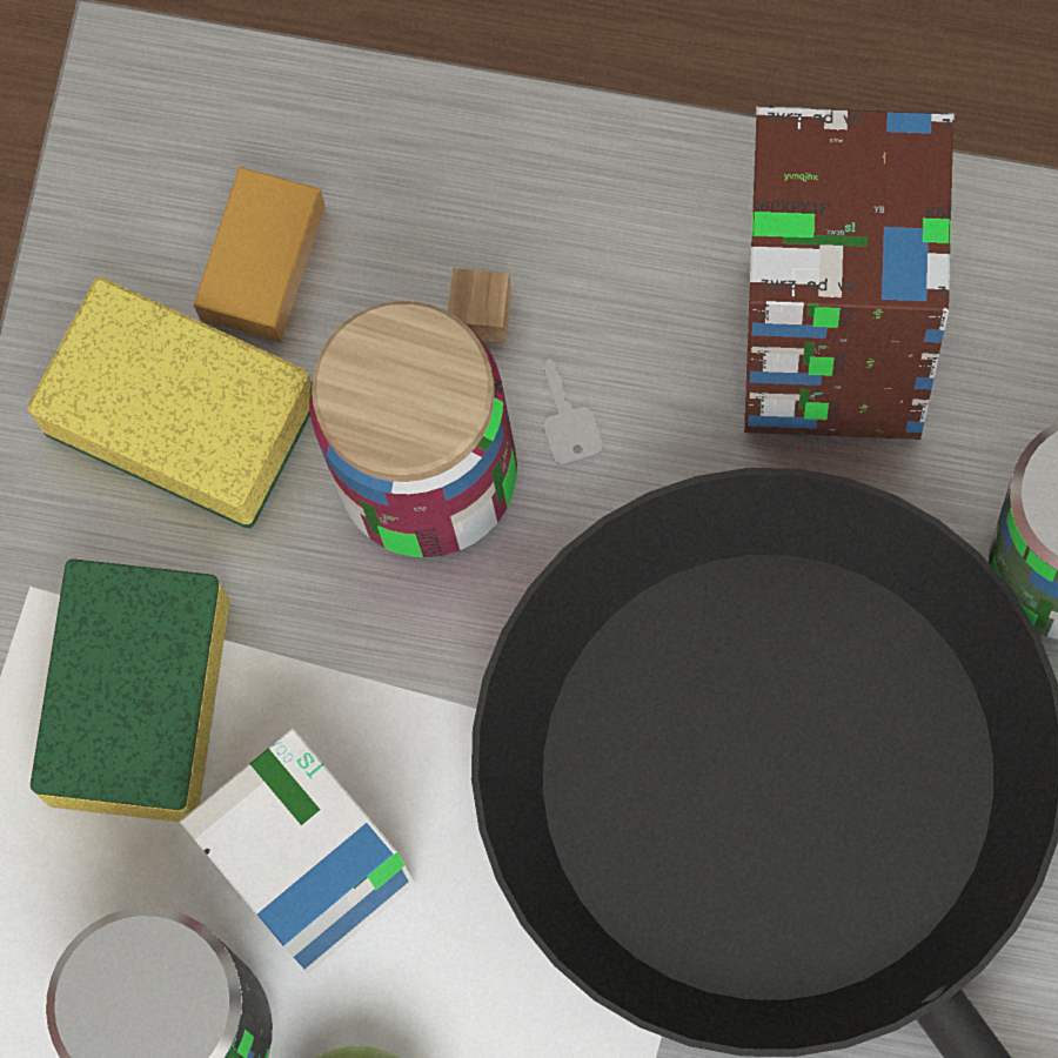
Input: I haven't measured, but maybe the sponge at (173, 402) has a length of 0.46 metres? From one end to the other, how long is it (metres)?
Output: 0.1 metres
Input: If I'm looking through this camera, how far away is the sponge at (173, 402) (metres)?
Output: 1.51 metres
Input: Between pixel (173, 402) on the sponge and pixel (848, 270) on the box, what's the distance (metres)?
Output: 0.31 metres
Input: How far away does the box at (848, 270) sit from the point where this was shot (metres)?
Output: 1.37 metres
